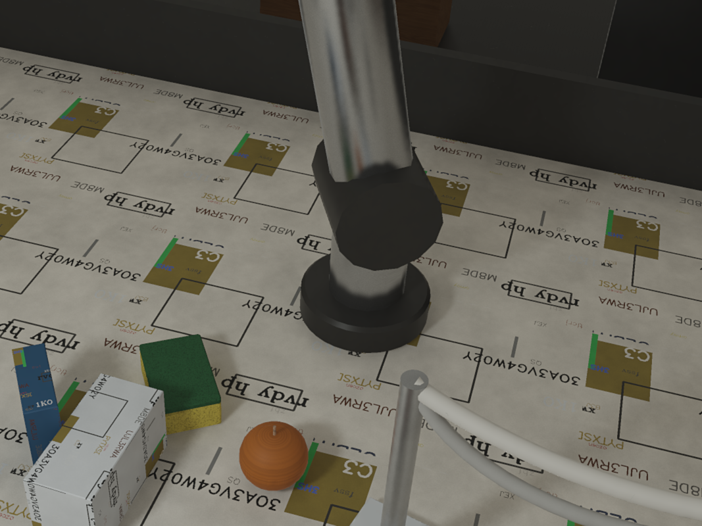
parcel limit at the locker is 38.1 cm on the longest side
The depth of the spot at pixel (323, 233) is 117.6 cm.
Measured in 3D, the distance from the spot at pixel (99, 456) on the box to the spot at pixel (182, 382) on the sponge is 13.5 cm.
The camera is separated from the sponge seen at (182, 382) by 93.3 cm.
